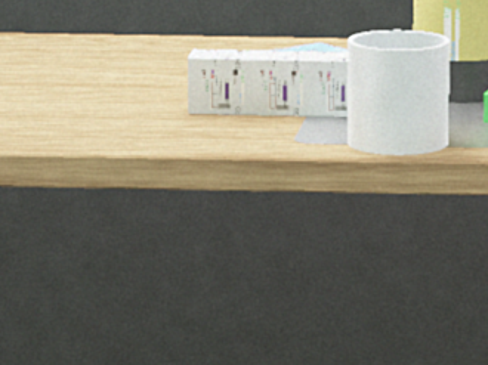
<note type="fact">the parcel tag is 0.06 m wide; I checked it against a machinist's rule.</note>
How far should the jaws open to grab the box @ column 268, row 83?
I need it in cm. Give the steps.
Depth ≈ 257.5 cm
Opposite edges: (267, 114), (269, 52)
Apparent size = √((269 − 267)² + (114 − 52)²) = 62 px
Focal length ≈ 2860 px
Real size = depth × apparent size ÷ focal length = 257.5 × 62 ÷ 2860 = 5.6 cm
